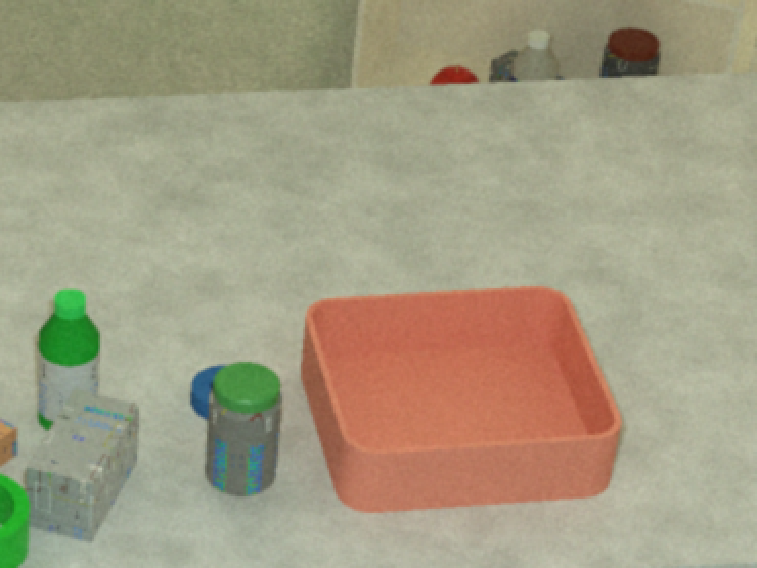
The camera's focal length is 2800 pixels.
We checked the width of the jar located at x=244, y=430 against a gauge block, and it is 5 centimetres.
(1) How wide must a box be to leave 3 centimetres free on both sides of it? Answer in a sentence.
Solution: That comes to 11 centimetres.
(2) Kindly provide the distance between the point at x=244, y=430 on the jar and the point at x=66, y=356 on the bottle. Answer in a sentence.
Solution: The point at x=244, y=430 on the jar and the point at x=66, y=356 on the bottle are 14 centimetres apart.
